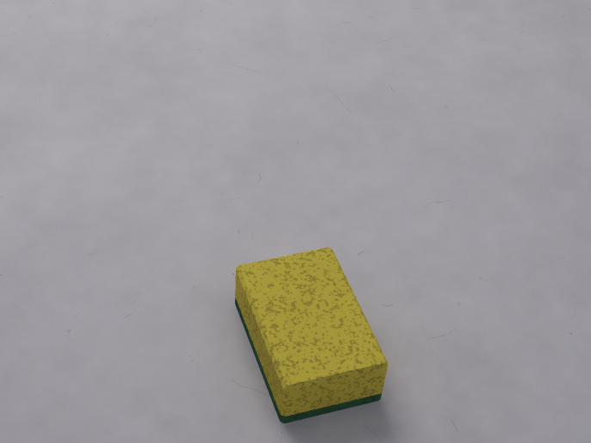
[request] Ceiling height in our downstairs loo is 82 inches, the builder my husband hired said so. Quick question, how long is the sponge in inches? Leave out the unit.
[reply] 3.8
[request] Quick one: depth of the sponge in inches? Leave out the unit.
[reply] 22.1
